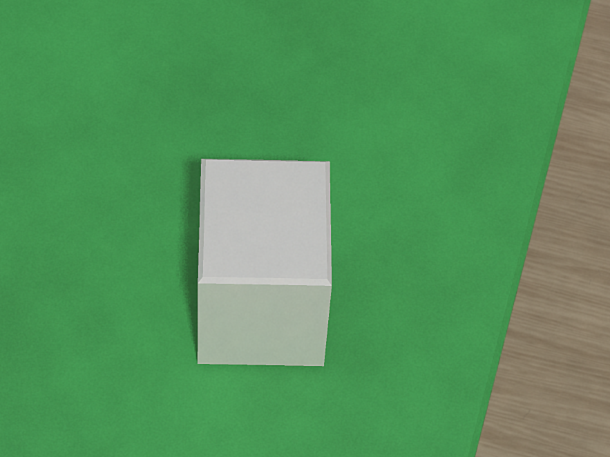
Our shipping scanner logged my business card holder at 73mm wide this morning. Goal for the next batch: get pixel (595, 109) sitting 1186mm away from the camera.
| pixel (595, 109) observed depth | 1631mm |
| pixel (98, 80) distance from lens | 729mm |
